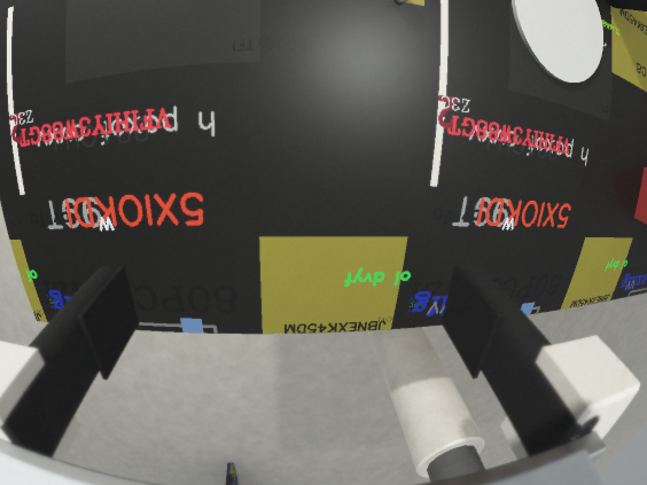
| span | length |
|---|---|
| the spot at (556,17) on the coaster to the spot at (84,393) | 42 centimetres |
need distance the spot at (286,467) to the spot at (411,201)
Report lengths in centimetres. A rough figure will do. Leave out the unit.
222

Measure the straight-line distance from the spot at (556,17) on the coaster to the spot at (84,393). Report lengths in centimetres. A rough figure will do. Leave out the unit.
42

